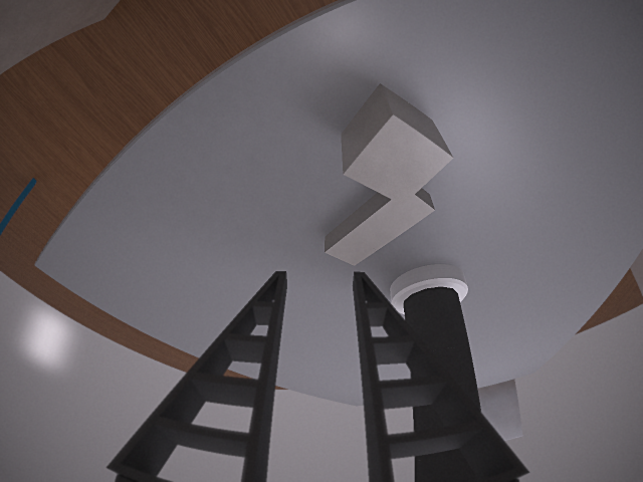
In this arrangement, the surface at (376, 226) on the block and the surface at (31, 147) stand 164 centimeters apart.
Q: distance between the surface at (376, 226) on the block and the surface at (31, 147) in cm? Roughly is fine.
164 centimeters.

